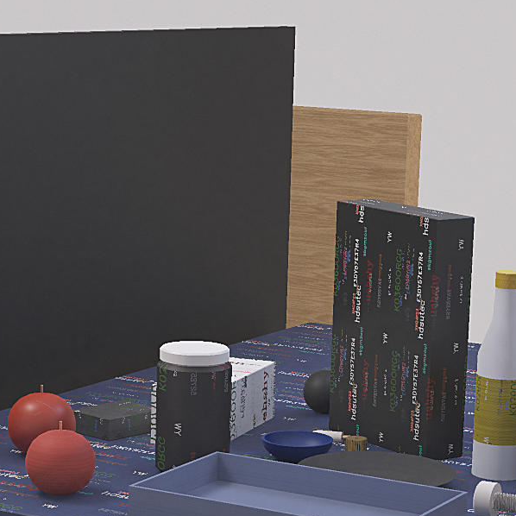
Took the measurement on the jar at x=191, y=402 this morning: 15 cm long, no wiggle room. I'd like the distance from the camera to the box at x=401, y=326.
~257 cm
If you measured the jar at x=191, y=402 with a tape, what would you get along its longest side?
15 cm
